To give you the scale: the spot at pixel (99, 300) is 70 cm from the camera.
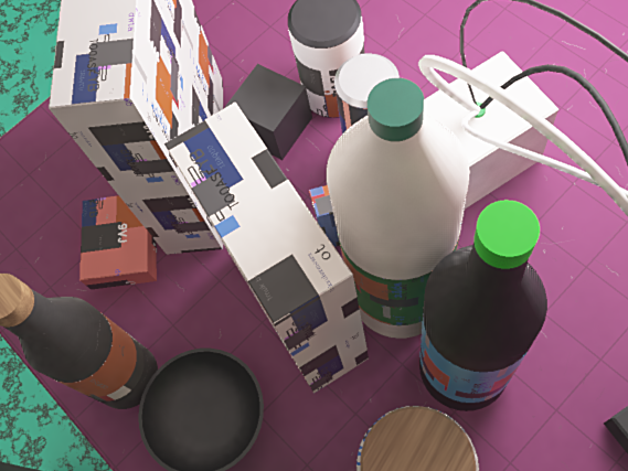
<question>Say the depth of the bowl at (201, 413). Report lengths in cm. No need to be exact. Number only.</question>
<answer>64</answer>
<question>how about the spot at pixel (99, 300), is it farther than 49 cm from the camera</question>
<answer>Yes.</answer>
